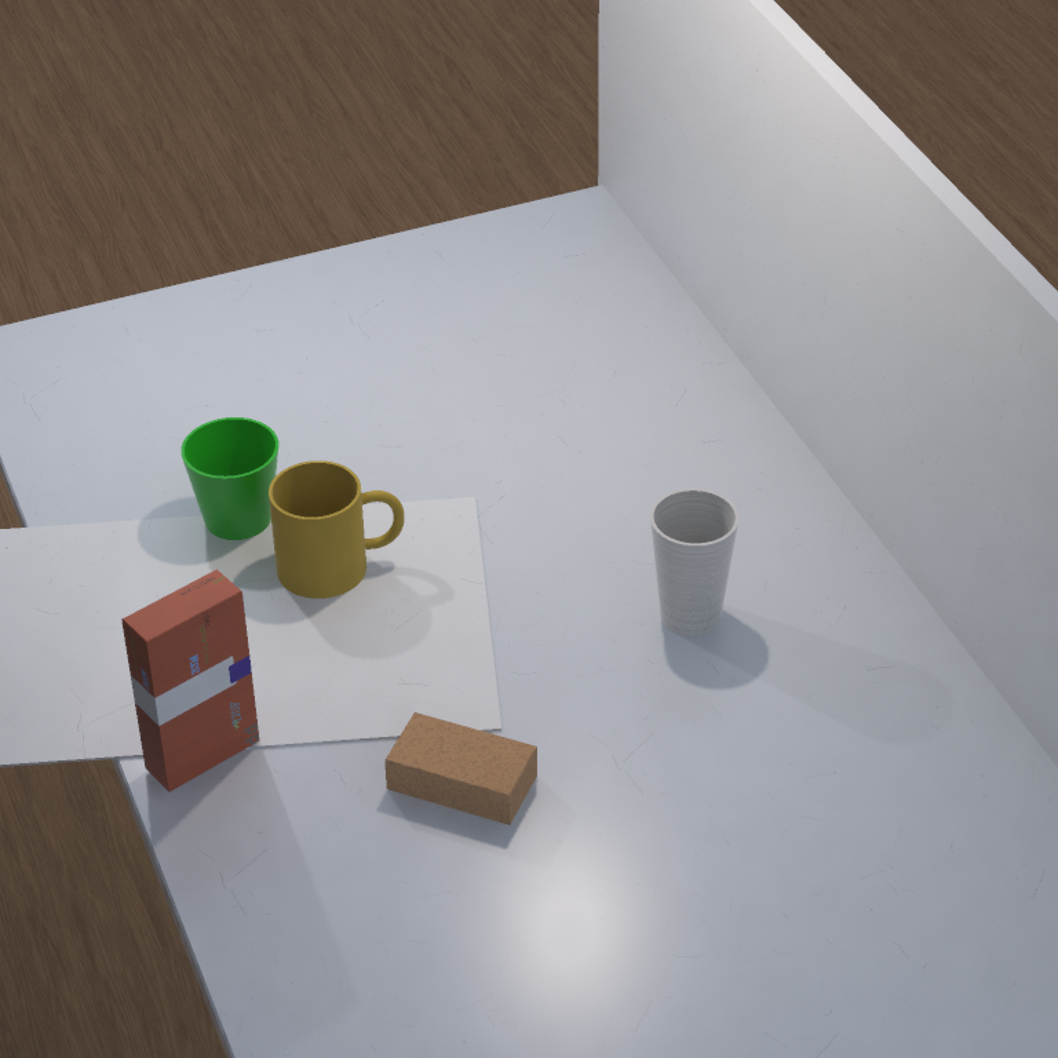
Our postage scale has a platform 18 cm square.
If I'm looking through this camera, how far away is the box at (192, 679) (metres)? 2.02
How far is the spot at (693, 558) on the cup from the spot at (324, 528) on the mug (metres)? 0.32
